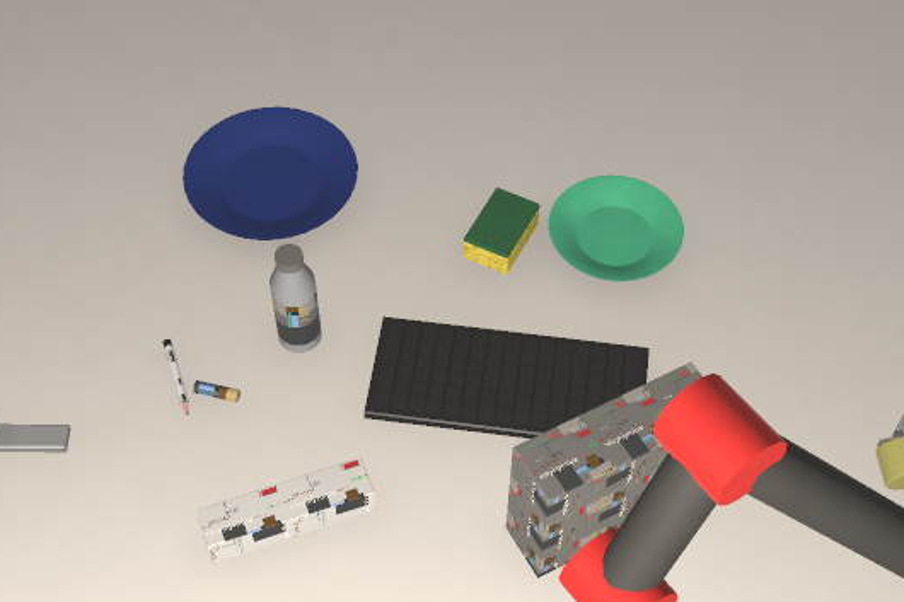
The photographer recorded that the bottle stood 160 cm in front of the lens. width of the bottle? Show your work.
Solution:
Depth = 160.0 cm (as stated)
Edges: (273, 300), (316, 295)
Apparent span = sqrt((316 - 273)^2 + (300 - 295)^2) = 43 px
Focal length ≈ 1430 px
Actual span = depth * apparent span / focal length = 160.0 * 43 / 1430 = 4.8 cm
